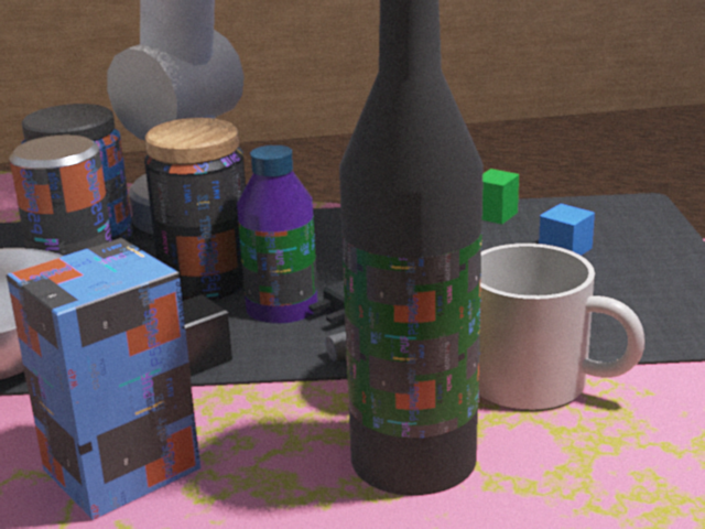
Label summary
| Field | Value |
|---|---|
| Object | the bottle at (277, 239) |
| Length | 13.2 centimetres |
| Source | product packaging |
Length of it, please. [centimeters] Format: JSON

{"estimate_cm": 13.2}

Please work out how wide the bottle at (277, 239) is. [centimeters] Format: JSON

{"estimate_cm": 5.3}

